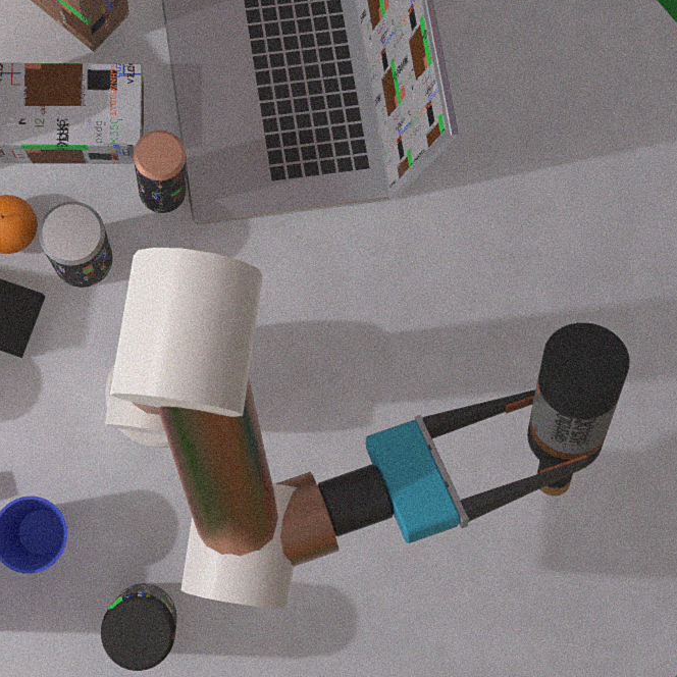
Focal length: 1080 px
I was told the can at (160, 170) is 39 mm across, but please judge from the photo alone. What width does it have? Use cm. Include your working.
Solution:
Distance from the camera ≈ 107.9 cm
Endpoints: (135, 173), (186, 170)
Size in pixels = √((186 - 135)² + (173 - 170)²) = 51 px
Physical size = distance from the camera · size in pixels / focal length = 107.9 · 51 / 1080 = 5.1 cm
